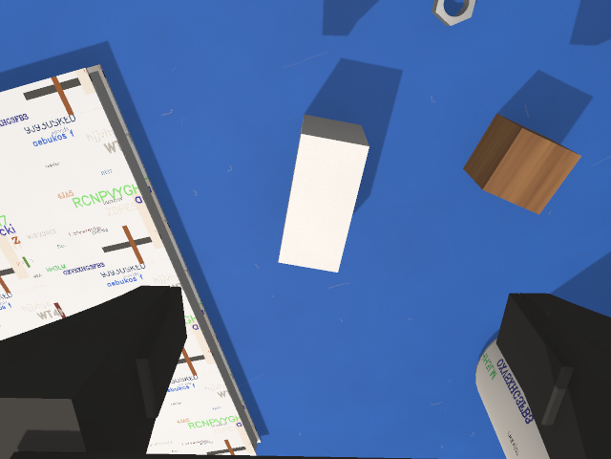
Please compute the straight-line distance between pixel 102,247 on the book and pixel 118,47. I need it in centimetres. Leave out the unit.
8

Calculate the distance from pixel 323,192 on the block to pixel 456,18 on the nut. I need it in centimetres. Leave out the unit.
8

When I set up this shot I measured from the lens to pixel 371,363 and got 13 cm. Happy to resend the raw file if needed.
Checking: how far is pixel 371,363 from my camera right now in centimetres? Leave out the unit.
13

